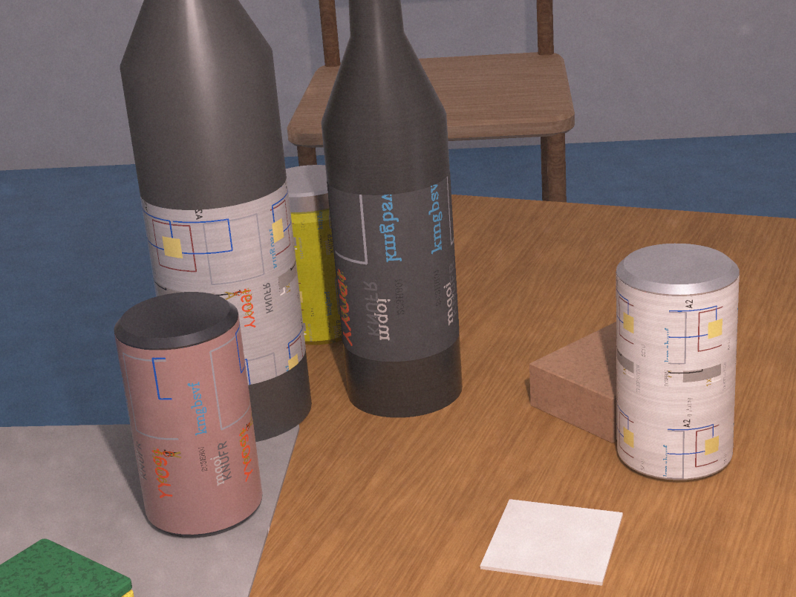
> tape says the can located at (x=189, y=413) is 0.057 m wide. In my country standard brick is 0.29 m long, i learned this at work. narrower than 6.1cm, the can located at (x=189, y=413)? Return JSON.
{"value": true}
